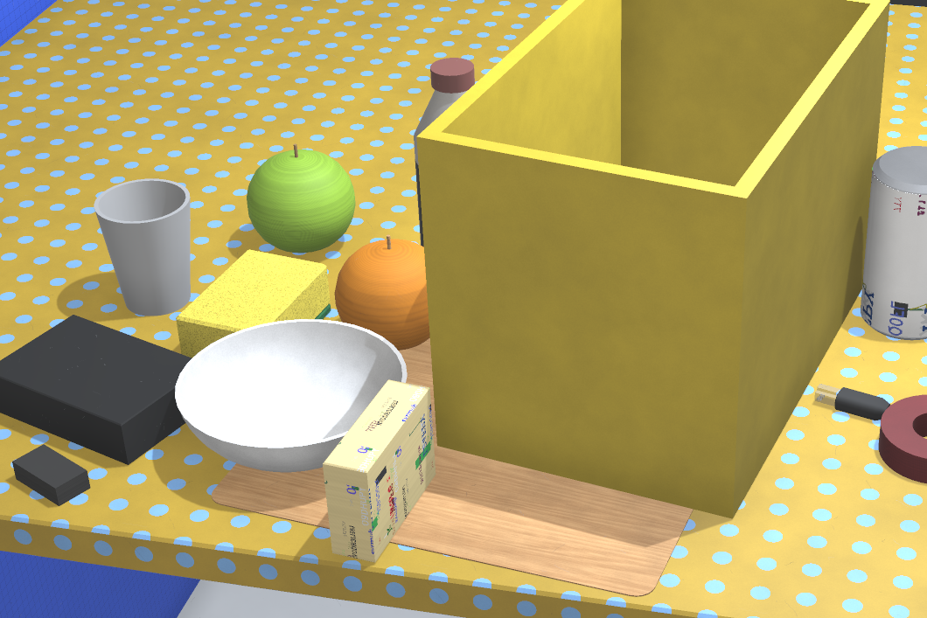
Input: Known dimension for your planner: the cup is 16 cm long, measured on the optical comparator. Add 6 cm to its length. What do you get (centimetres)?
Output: 22 cm
